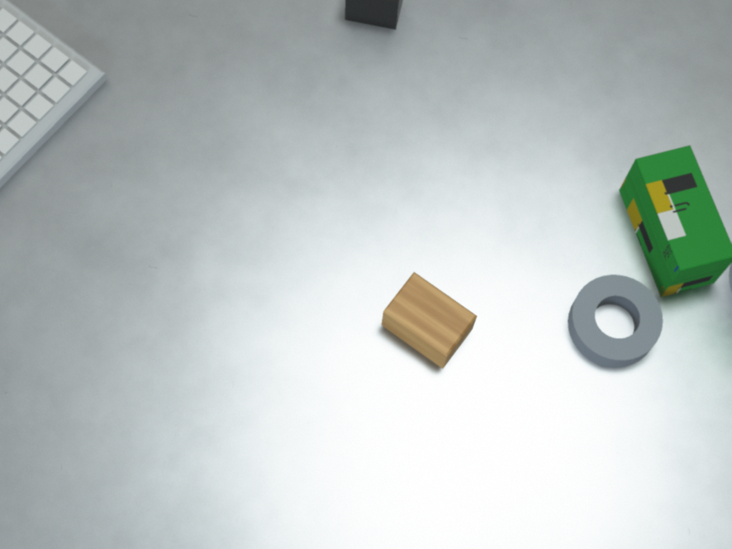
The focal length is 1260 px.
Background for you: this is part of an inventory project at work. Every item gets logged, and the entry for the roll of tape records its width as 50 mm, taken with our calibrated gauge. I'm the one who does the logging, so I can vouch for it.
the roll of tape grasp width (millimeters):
50
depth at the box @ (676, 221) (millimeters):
695
